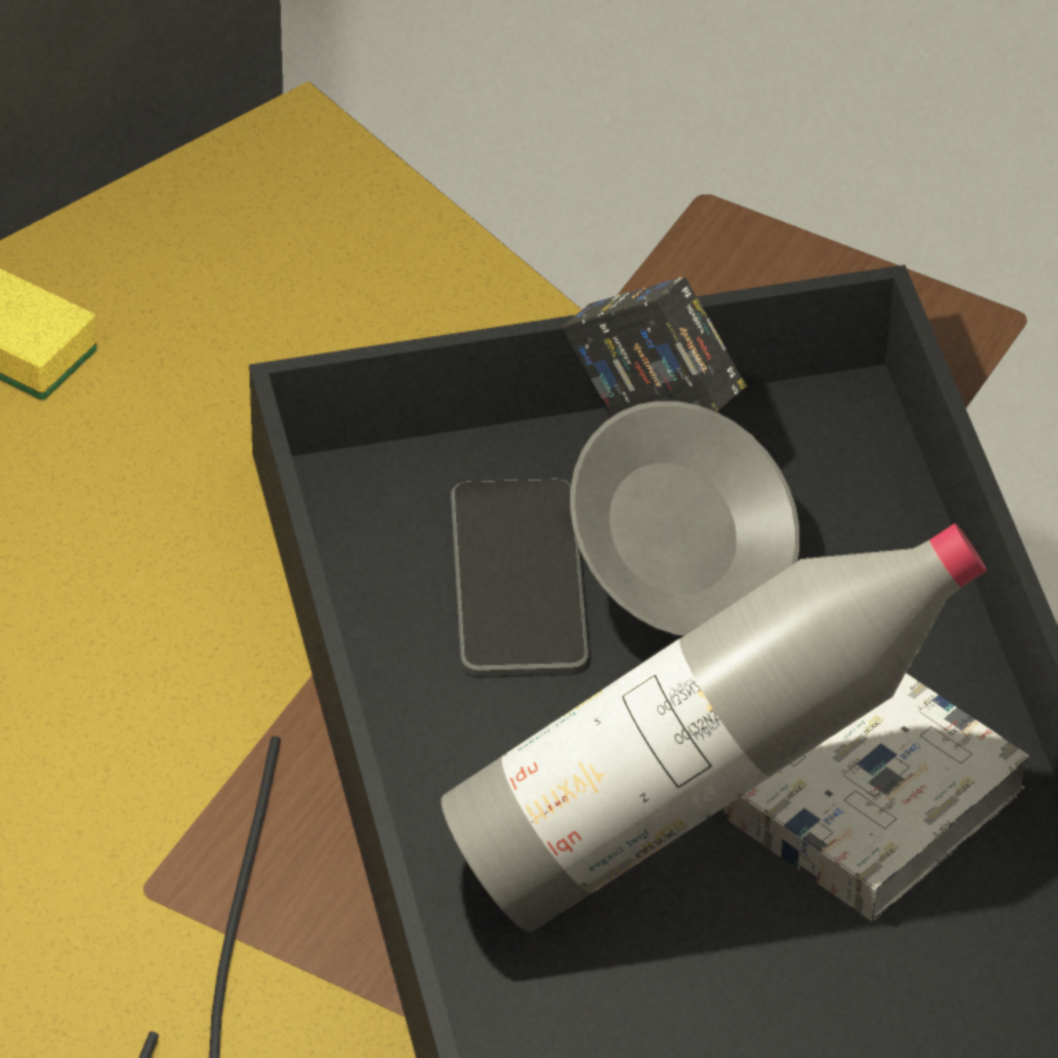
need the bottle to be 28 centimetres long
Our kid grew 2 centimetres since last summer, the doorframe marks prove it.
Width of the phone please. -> roughly 7 centimetres
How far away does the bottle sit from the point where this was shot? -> It's roughly 248 centimetres from the lens.
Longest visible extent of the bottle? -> It's about 31 centimetres long.
